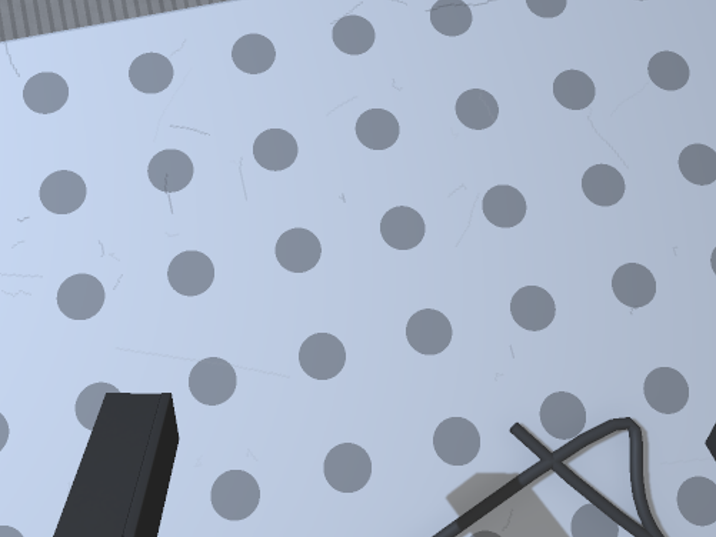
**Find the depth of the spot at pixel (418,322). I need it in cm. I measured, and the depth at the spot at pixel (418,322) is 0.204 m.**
20.4

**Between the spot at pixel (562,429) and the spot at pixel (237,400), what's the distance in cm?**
9.9

